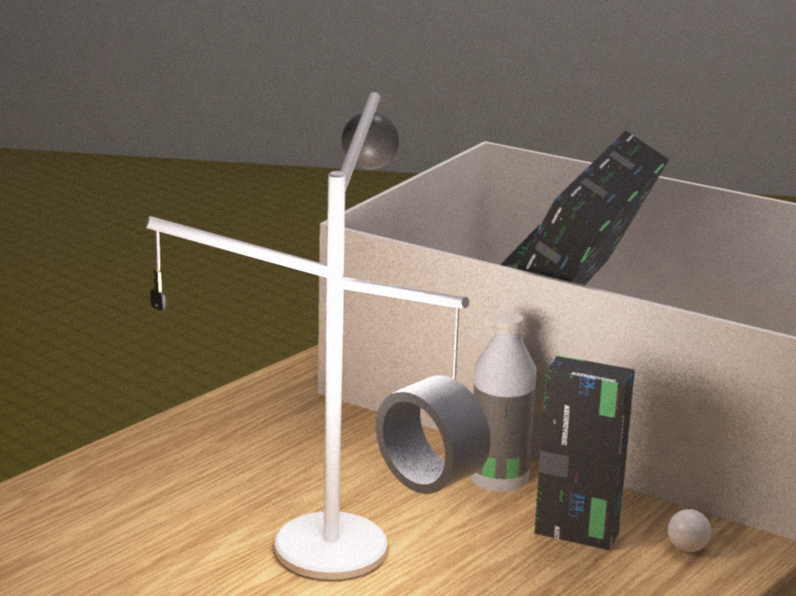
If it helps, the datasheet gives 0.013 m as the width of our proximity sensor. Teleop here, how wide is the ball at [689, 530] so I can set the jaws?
0.04 m.
